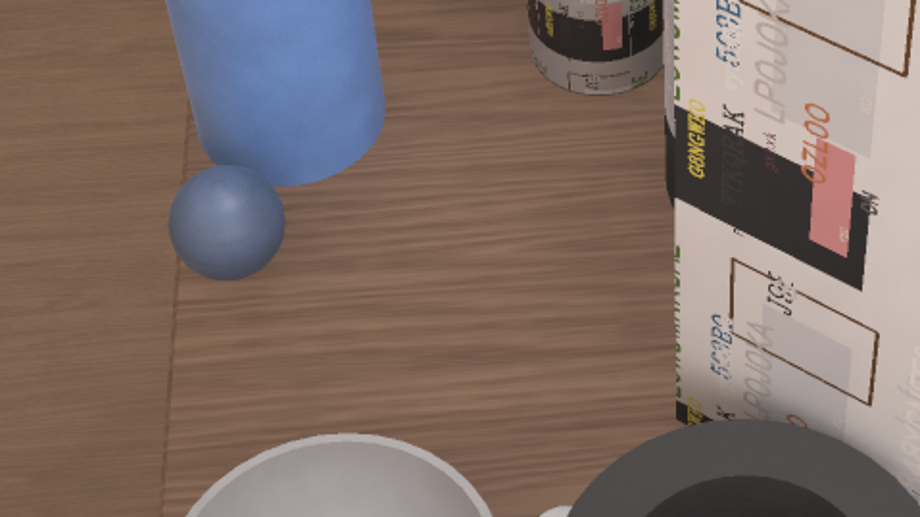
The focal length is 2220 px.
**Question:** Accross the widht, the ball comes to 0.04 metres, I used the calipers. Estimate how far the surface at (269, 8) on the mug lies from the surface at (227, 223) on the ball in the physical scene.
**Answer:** 0.08 metres

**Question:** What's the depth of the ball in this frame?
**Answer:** 0.77 metres

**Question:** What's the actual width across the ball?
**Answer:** 0.04 metres

